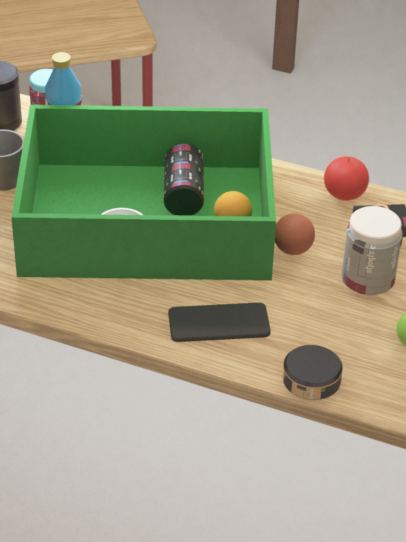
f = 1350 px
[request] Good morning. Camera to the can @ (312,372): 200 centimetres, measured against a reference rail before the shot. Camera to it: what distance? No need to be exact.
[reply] 200 centimetres
